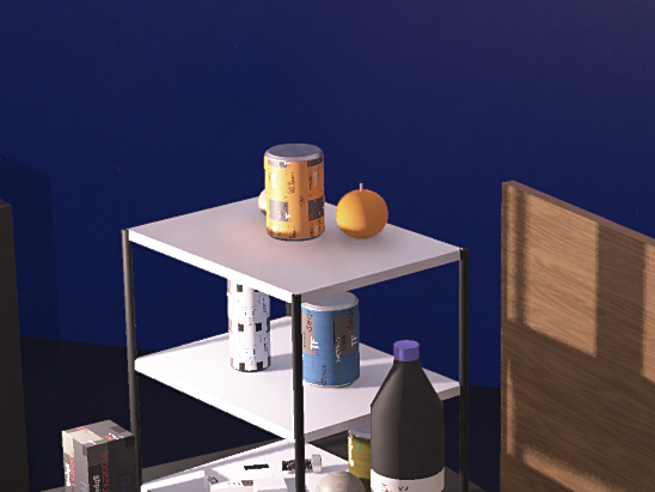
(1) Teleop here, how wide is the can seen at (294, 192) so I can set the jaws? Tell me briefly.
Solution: The width of the can seen at (294, 192) is 0.07 m.
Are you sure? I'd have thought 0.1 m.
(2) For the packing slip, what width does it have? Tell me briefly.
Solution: In reality, the can seen at (294, 192) is 0.07 m wide.
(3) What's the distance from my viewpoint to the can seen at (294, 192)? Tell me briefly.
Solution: The camera is separated from the can seen at (294, 192) by 3.25 m.
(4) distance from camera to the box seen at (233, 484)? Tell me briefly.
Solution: The range from the camera to the box seen at (233, 484) is 3.39 m.
